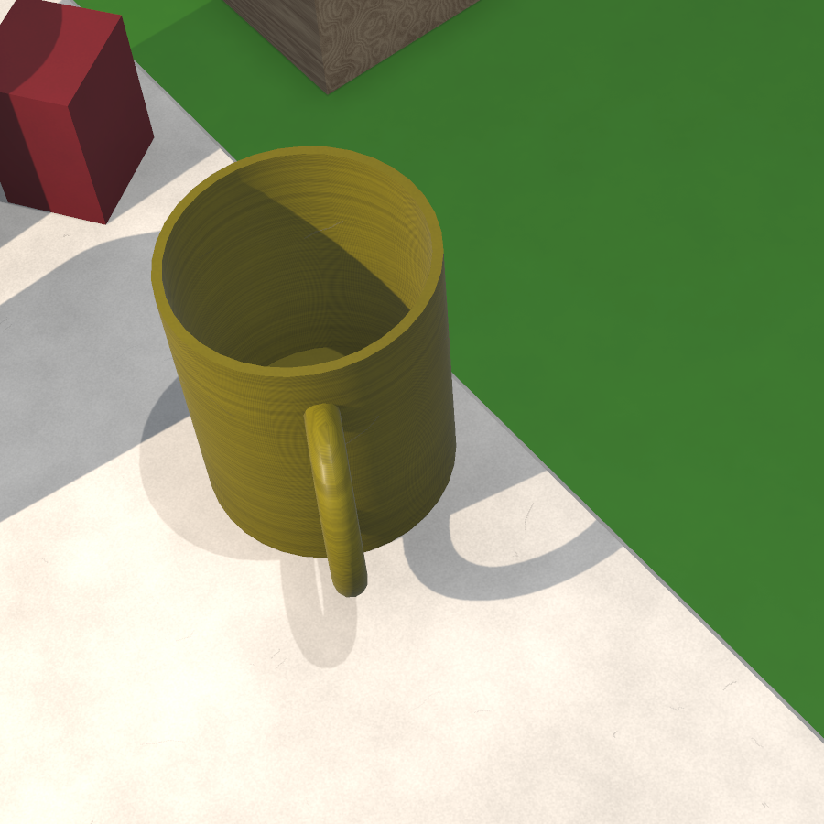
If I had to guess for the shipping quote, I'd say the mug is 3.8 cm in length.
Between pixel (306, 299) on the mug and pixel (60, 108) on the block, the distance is 10.6 cm.
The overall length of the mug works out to 12.6 cm.
